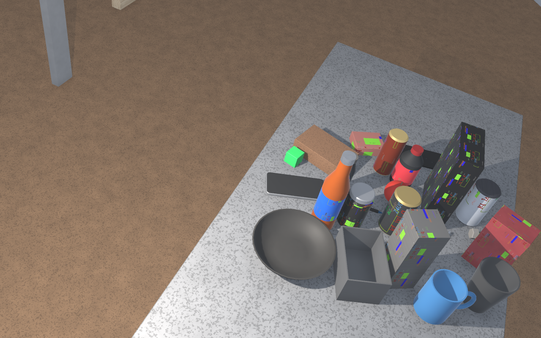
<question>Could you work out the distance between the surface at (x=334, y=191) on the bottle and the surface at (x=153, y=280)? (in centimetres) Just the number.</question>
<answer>109.4</answer>
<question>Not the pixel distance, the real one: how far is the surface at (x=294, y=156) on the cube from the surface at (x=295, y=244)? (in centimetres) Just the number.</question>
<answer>26</answer>
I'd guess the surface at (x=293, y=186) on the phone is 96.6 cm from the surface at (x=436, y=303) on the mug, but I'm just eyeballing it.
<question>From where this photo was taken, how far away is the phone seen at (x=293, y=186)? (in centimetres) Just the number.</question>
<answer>128.1</answer>
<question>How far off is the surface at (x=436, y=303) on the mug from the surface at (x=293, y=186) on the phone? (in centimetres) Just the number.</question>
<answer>44.1</answer>
